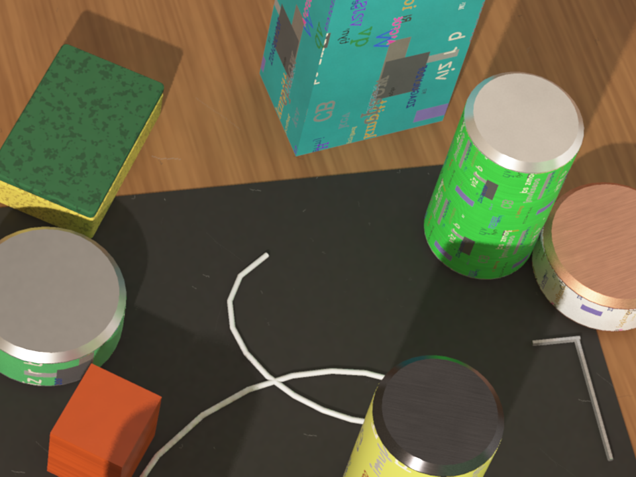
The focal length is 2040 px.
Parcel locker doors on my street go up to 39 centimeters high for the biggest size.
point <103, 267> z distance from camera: 112 centimeters
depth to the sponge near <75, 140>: 116 centimeters
